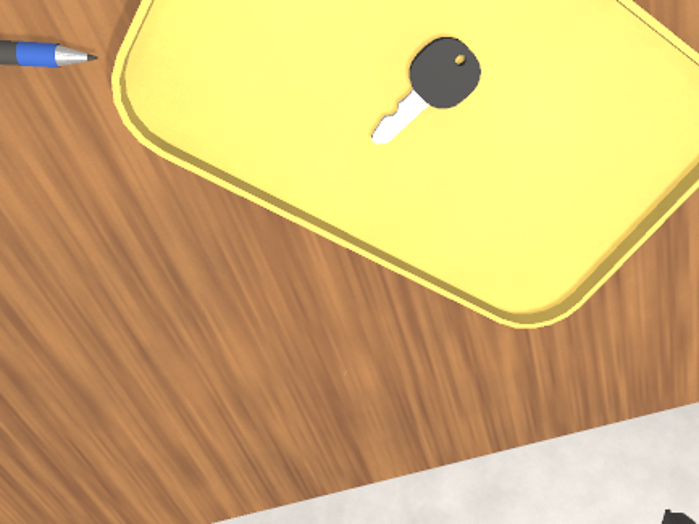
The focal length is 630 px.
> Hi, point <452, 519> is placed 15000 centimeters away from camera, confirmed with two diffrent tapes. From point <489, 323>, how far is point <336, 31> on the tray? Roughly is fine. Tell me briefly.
Just about 16 centimeters.
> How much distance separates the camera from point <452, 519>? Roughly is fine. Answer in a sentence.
Roughly 66 centimeters. The 15000 centimeters figure must have the wrong number or unit.
